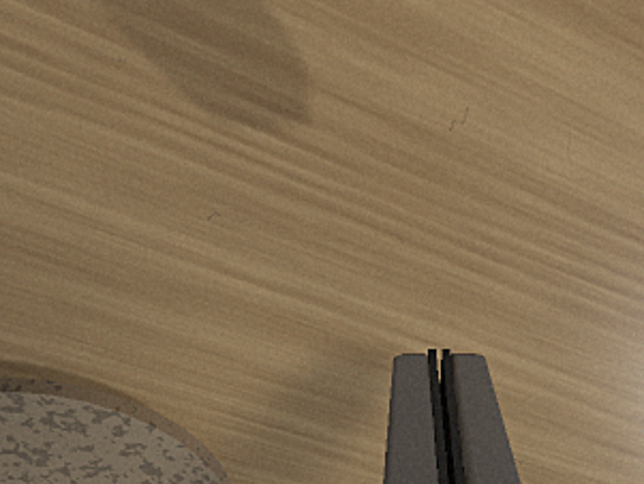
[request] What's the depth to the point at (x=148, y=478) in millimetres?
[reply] 189 millimetres
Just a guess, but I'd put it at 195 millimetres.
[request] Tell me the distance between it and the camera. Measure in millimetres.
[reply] 189 millimetres
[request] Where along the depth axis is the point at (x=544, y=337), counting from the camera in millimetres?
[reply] 157 millimetres
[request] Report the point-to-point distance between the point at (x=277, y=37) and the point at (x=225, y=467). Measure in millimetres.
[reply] 122 millimetres
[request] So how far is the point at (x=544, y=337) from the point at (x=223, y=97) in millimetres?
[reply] 90 millimetres
